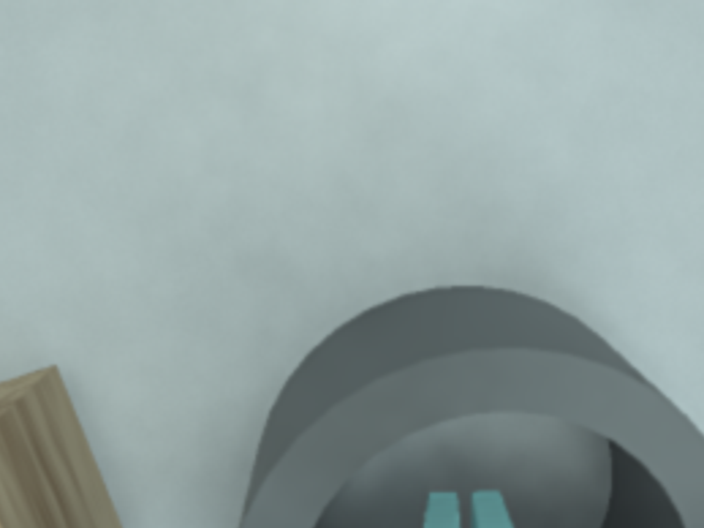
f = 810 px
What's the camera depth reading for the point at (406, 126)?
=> 18.1 cm
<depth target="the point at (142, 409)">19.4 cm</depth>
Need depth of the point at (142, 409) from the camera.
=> 19.4 cm
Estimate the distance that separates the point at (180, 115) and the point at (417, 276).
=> 6.4 cm
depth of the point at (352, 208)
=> 18.5 cm
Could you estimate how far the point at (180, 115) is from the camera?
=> 18 cm
